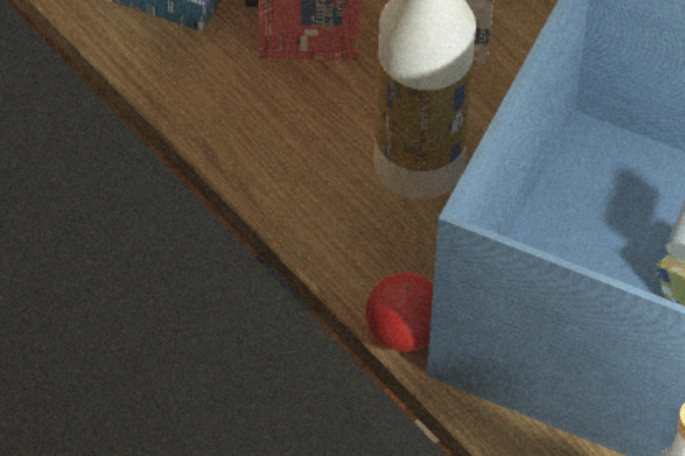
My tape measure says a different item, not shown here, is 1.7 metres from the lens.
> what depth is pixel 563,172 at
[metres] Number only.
2.64
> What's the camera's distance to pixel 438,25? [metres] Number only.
2.46
